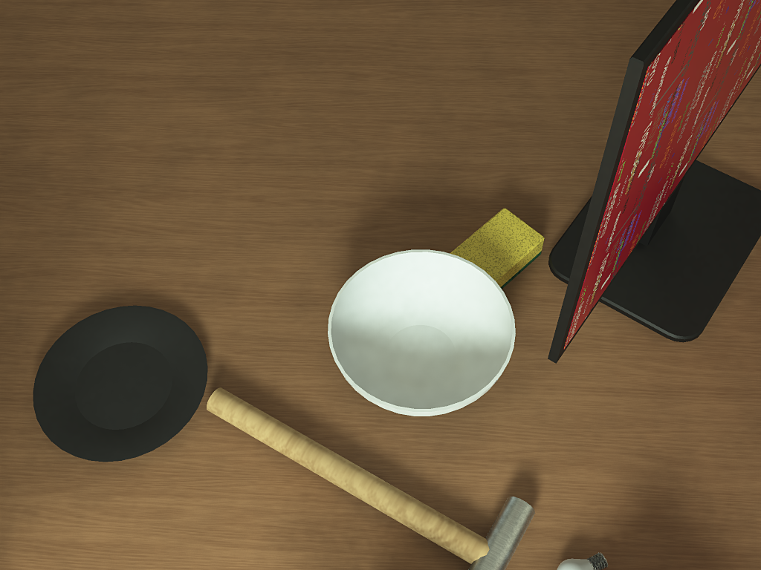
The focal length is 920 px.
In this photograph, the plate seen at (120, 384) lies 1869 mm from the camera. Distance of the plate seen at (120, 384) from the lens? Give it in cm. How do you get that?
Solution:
Distance from the camera = 186.9 cm (your figure)
There's nothing to calculate: the depth is 186.9 cm.
